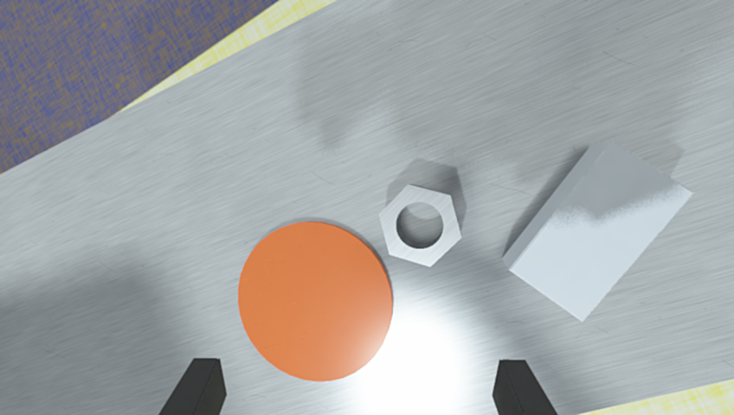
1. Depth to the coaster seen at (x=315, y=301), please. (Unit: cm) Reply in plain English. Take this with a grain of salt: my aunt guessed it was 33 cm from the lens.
I'd estimate 23.8 cm.
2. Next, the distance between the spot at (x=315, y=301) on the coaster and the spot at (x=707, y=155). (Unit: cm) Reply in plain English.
They're about 21.9 cm apart.
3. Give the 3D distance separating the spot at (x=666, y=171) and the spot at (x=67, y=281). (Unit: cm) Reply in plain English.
That's roughly 37.7 cm.
